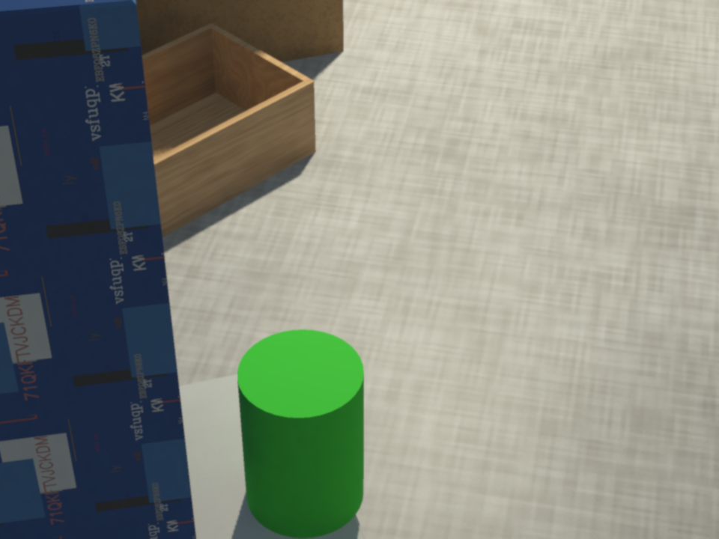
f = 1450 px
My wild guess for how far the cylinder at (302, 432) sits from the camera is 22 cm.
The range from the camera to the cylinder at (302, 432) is 42.8 cm.
